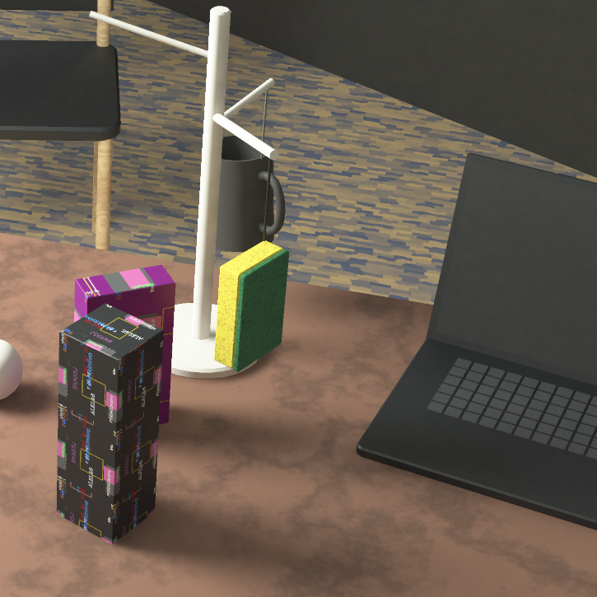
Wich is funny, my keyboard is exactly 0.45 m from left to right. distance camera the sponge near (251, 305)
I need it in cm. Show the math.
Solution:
Real size: about 12.3 cm
Edges: (245, 366), (255, 245)
Apparent size = sqrt((255 - 245)^2 + (366 - 245)^2) = 121 px
Focal length: about 1820 px
Distance = focal length * real size / apparent size = 1820 * 12.3 / 121 = 185.0 cm
